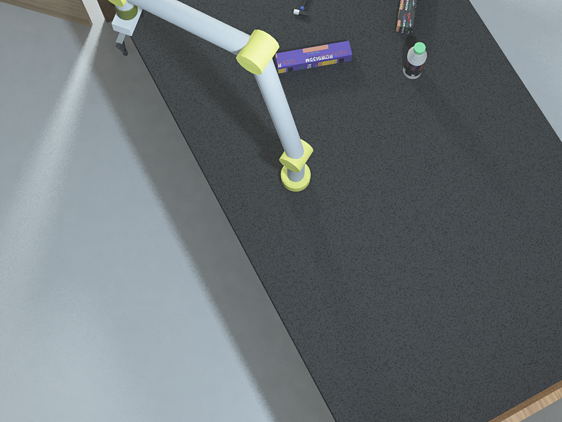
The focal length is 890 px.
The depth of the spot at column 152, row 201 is 3.1 m.
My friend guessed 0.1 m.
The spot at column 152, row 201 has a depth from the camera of 3.1 m.
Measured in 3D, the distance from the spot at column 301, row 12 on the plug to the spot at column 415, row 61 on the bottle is 0.4 m.
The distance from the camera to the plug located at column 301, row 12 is 2.5 m.
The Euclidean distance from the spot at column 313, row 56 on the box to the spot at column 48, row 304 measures 1.3 m.
